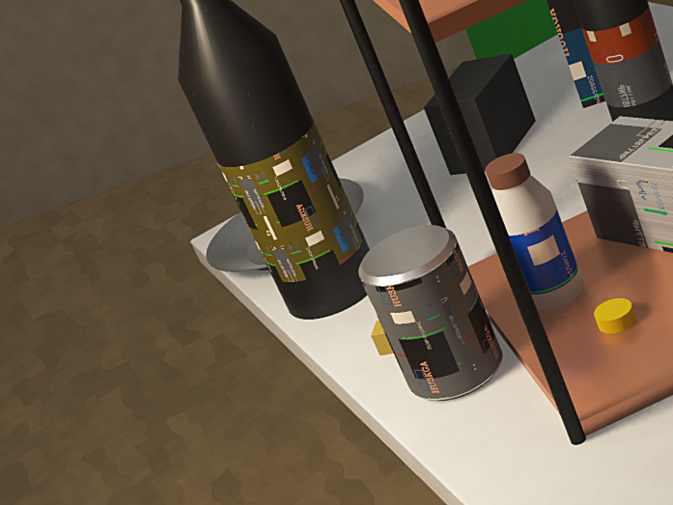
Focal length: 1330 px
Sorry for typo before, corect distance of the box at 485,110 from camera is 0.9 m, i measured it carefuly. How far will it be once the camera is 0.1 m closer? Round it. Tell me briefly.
Going by the figure you gave, it's 0.8 m.
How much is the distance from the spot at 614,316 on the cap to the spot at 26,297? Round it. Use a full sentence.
Between the spot at 614,316 on the cap and the spot at 26,297, the distance is 2.15 m.
